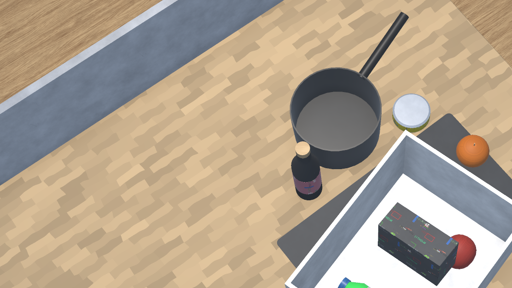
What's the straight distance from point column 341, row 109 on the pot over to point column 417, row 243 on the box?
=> 0.44 m
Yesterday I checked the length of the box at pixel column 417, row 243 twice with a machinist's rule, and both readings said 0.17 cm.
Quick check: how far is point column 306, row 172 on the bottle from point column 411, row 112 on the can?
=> 0.32 m
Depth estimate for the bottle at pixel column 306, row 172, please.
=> 2.09 m
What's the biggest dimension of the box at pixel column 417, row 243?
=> That 0.17 cm doesn't fit this picture. I'd estimate 0.17 m.
